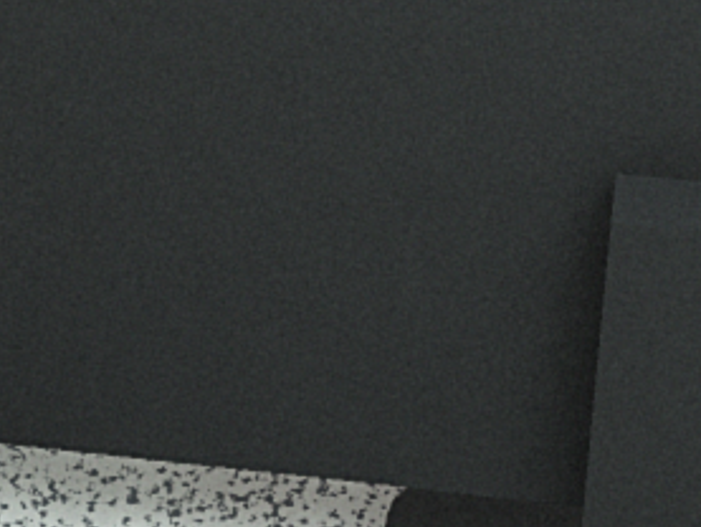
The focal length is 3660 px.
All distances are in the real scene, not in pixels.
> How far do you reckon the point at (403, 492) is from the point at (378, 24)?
0.34 meters
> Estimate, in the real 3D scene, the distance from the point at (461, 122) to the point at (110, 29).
0.13 meters
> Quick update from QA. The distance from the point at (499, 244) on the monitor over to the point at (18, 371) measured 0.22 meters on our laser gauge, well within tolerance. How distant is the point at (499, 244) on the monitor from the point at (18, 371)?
0.22 meters
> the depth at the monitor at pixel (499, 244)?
1.43 meters
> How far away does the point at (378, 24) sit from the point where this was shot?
1.36 meters
